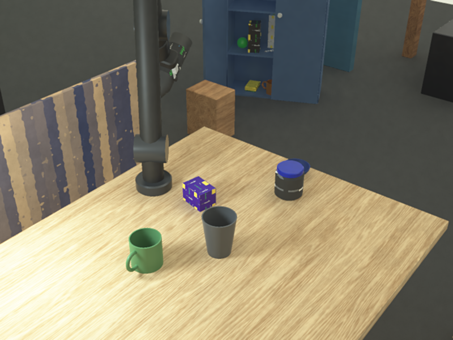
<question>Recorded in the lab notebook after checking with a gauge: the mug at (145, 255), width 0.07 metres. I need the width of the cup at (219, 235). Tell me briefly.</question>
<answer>Measured across, the cup at (219, 235) comes to 0.07 metres.</answer>
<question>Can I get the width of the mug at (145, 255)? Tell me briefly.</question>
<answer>Edge to edge, the mug at (145, 255) spans 0.07 metres.</answer>
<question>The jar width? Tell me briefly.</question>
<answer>The span of the jar from edge to edge is 0.07 metres.</answer>
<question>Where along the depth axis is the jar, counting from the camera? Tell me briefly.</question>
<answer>The jar has a depth from the camera of 1.51 metres.</answer>
